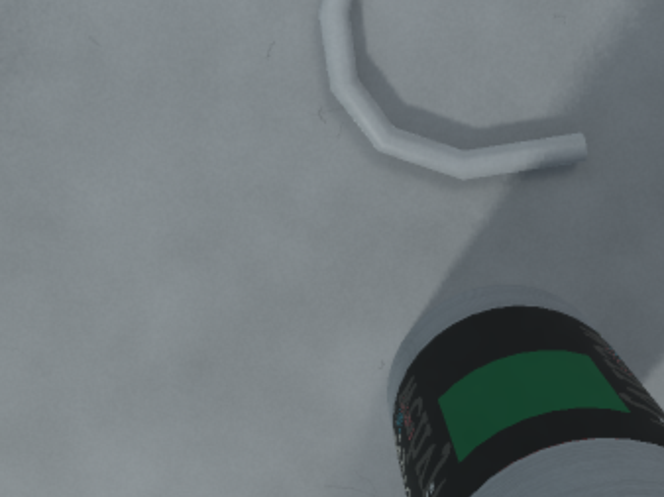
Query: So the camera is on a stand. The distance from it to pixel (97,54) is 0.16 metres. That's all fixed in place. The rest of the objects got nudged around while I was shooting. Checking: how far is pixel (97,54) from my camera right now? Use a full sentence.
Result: The distance from the camera to pixel (97,54) is 0.16 metres.
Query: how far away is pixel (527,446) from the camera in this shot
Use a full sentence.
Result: The camera sees pixel (527,446) at a depth of 0.122 metres.
